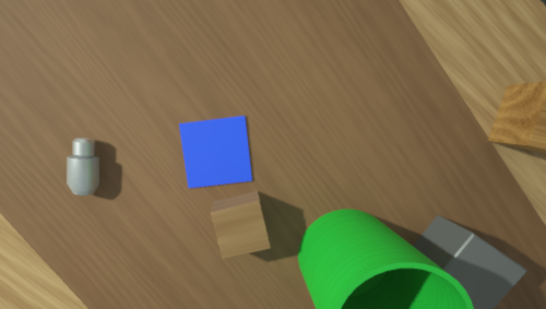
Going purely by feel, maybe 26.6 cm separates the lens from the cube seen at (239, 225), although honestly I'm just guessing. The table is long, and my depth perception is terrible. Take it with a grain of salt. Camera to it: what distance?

26.1 cm

